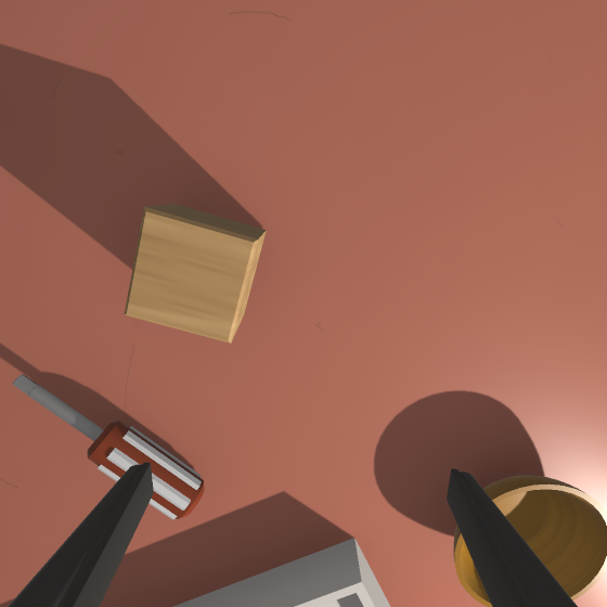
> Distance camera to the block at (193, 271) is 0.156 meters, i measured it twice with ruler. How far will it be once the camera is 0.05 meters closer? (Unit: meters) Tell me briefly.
It works out to 0.106 meters.
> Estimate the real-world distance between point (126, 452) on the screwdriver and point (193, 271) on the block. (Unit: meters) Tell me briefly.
It comes to 0.106 meters.
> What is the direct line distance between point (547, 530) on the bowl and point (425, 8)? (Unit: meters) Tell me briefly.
I get 0.271 meters.
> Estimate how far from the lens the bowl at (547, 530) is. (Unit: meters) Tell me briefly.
Depth: 0.233 meters.
